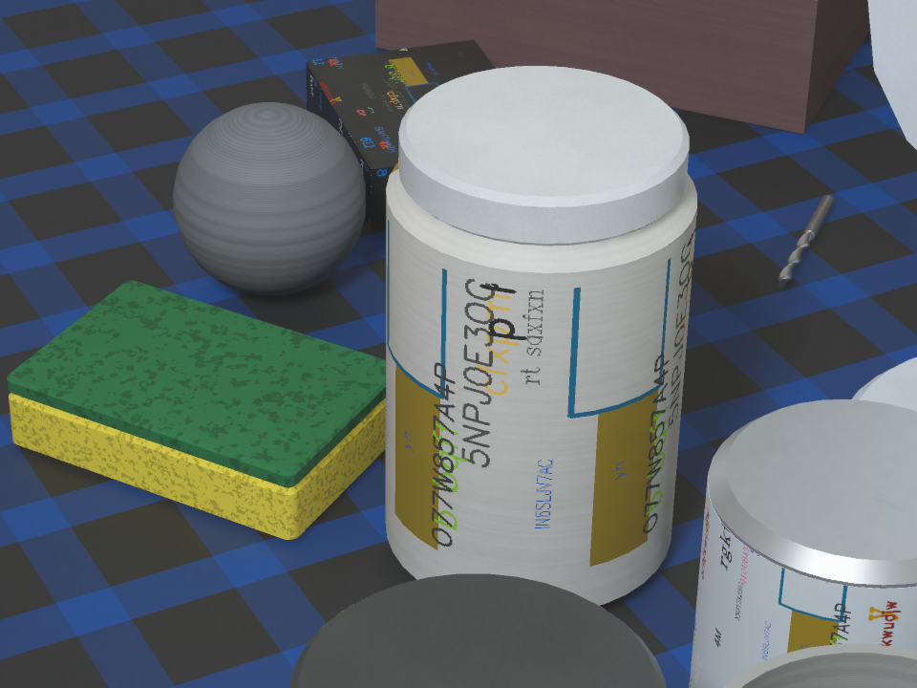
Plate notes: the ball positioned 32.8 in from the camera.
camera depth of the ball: 32.8 in
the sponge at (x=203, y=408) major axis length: 4.4 in
